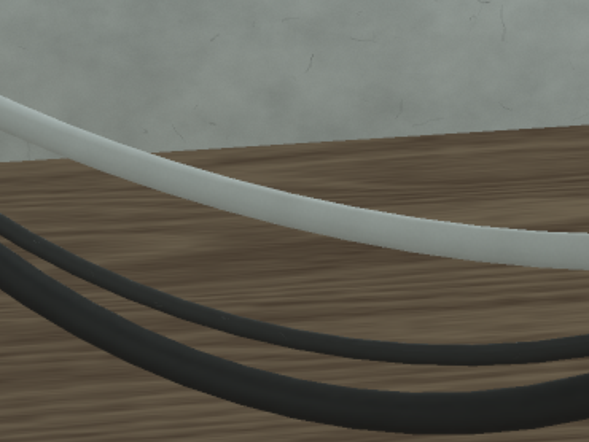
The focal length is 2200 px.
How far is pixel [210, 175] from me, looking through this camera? 23 inches
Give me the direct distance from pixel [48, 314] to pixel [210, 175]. 3.6 inches
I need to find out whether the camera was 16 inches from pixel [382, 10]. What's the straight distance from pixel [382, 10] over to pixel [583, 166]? 8.6 inches
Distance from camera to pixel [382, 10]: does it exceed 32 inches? yes
